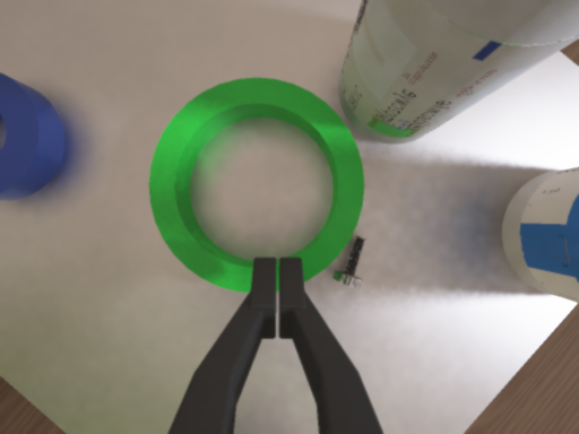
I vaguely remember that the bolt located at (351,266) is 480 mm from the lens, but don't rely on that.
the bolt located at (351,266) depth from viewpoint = 178 mm
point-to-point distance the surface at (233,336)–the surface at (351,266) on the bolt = 92 mm
